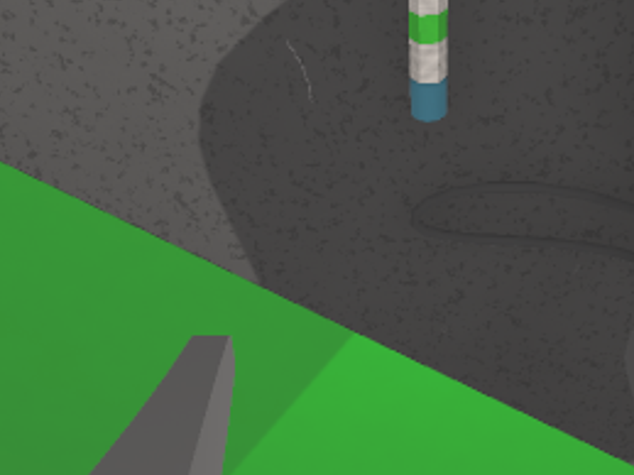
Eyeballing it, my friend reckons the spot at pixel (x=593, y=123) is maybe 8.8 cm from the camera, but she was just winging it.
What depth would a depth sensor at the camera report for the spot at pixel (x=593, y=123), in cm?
about 22.4 cm

